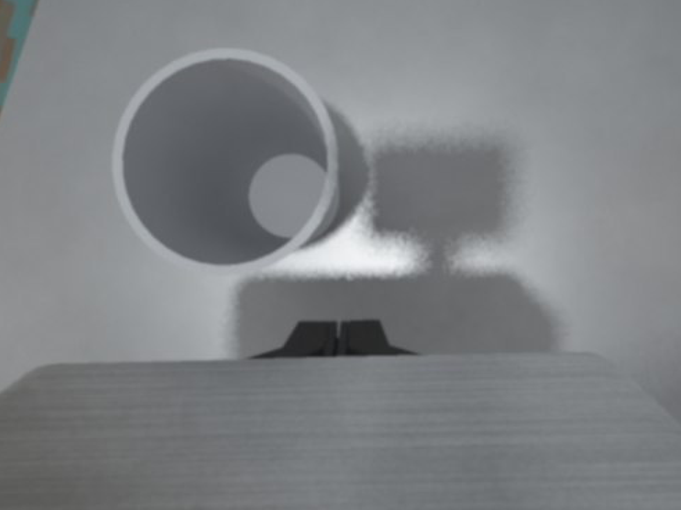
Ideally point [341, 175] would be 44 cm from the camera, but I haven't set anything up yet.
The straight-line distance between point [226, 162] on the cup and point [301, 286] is 7 cm.
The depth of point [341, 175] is 24.2 cm.
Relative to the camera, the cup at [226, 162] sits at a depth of 21.2 cm.
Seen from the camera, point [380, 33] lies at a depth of 23.9 cm.
